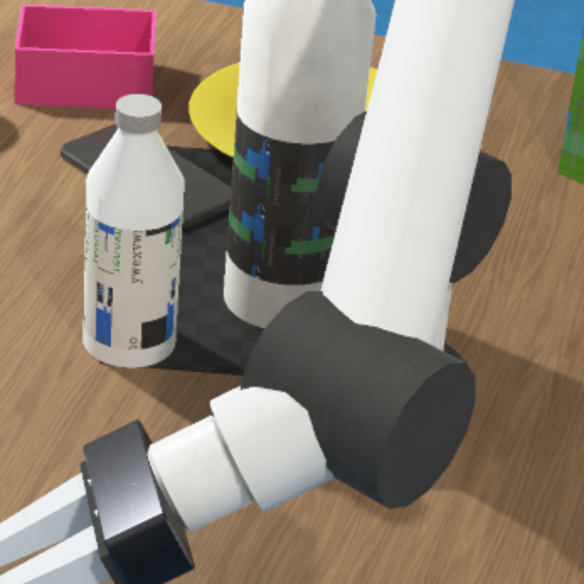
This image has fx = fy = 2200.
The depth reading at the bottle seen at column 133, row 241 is 1.47 m.
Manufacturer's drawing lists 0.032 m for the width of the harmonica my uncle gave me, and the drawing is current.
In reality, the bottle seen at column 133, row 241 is 0.06 m wide.
